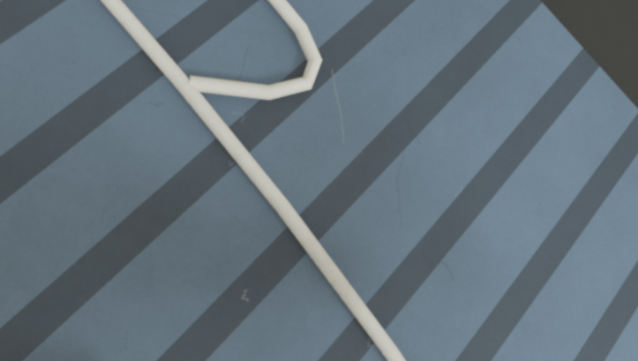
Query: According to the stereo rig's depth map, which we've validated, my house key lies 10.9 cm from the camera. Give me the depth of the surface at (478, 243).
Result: 16.2 cm
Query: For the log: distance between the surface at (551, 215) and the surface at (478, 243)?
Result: 3 cm
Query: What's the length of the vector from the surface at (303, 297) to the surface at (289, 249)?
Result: 1.4 cm
